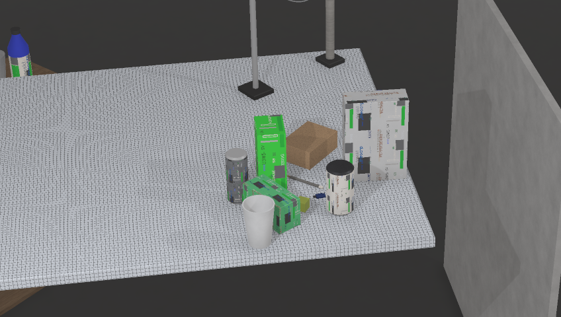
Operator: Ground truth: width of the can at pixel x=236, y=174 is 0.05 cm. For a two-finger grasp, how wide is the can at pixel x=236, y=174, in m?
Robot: It looks closer to 0.05 meters, so I'd double-check that 0.05 cm.
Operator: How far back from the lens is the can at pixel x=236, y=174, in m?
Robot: Around 3.14 meters.
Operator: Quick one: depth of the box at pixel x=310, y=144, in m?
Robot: Around 3.32 meters.
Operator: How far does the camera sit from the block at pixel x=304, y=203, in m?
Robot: Around 3.15 meters.
